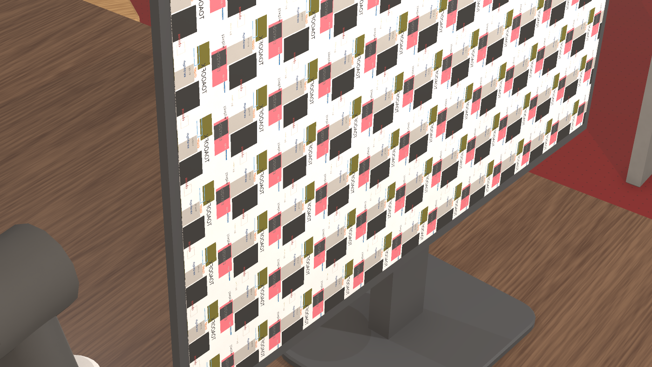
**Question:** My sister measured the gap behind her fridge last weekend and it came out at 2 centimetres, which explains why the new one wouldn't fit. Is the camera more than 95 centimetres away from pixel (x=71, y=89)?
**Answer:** Yes.

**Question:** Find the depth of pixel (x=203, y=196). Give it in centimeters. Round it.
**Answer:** 79 centimetres from the camera.

